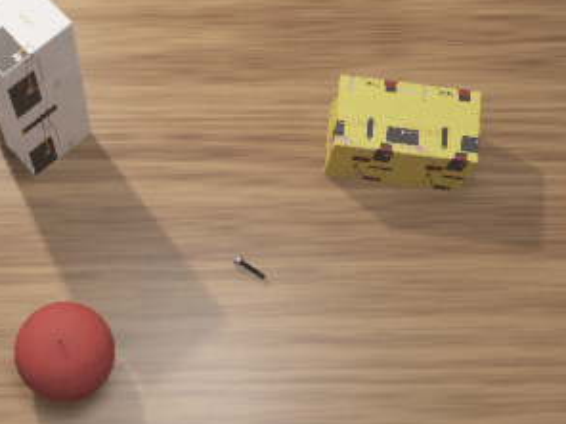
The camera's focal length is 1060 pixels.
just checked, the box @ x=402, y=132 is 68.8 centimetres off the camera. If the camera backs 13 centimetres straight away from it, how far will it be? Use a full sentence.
That comes to 81.8 centimetres.

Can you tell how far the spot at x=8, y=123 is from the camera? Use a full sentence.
Relative to the camera, the spot at x=8, y=123 sits at a depth of 65.3 centimetres.

